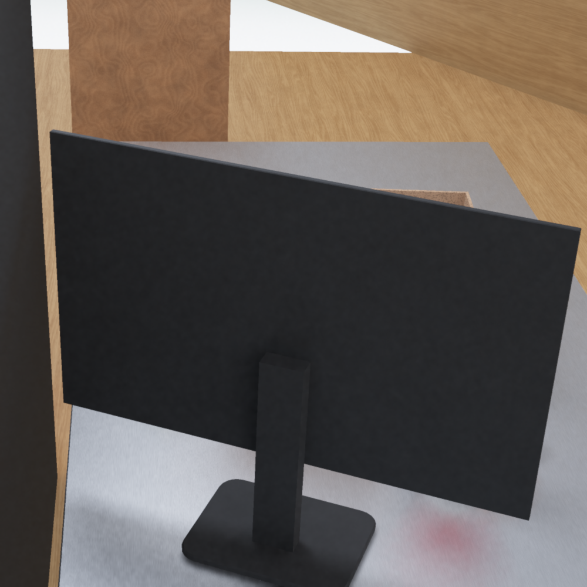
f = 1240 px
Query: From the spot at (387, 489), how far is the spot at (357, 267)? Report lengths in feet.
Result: Just about 1.5 ft.
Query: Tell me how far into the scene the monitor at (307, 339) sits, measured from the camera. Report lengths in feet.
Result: Close to 4.7 ft.
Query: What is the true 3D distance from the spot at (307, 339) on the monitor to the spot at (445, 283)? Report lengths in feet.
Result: They're about 0.6 ft apart.
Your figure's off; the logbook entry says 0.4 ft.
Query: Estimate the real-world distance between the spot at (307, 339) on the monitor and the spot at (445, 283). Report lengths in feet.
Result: From what you told me, 0.4 ft.
